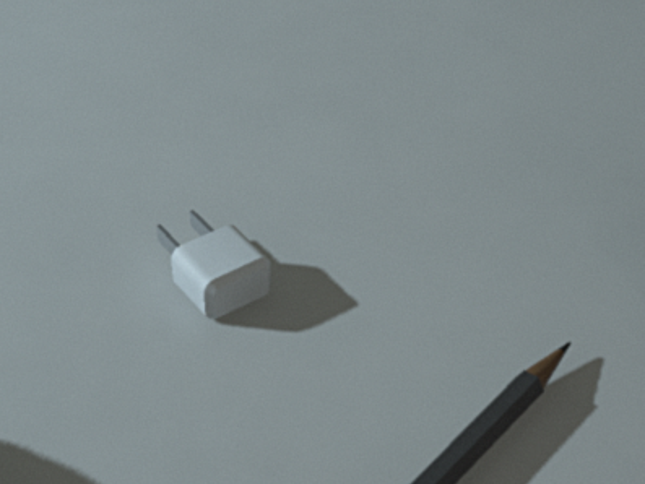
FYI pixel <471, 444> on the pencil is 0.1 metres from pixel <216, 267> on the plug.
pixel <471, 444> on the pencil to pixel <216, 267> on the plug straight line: 0.1 metres
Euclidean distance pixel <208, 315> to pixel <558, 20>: 0.219 metres
